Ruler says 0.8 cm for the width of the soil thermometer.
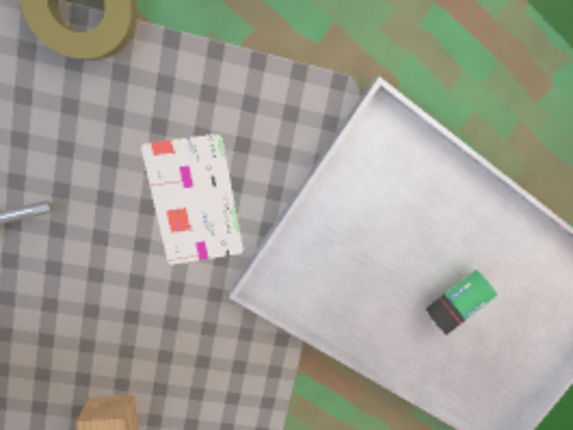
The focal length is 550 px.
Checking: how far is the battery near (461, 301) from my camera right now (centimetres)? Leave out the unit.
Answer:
39.1
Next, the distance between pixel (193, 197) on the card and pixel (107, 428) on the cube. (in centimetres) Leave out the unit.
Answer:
17.6
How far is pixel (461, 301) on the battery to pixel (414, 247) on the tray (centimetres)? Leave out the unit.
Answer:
5.4
